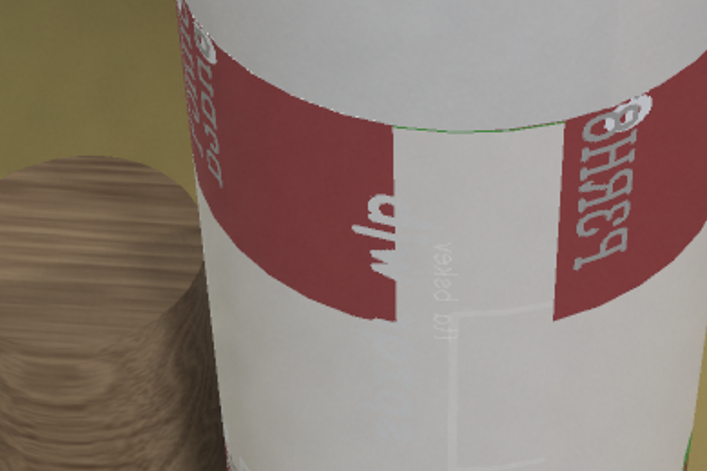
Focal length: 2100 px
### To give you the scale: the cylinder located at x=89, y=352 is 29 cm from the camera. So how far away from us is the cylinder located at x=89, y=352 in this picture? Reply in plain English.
The distance between the lens and the cylinder located at x=89, y=352 is 29 cm.

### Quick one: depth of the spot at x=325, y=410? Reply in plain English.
The z-distance from the camera to the spot at x=325, y=410 is 25 cm.

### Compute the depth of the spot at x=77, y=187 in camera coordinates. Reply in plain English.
Seen from the camera, the spot at x=77, y=187 lies at a depth of 31 cm.

